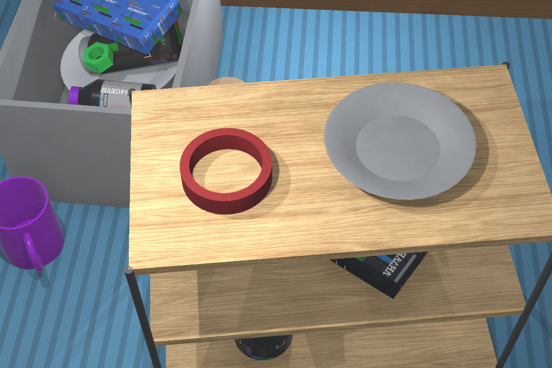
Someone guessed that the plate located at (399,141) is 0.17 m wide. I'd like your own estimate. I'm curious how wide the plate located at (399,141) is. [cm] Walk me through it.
Depth ≈ 88.5 cm
Edge pixels: (324, 140), (475, 140)
Size in the image = 475 - 324 = 151 px
Focal length ≈ 830 px
Real size = depth × size in the image / focal length = 88.5 × 151 / 830 = 16.1 cm
